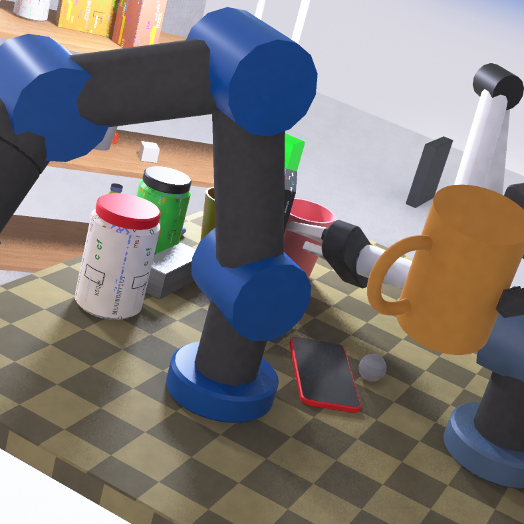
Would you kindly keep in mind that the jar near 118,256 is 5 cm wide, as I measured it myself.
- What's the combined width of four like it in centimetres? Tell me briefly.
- Going by the figure you gave, it's 20 centimeters.
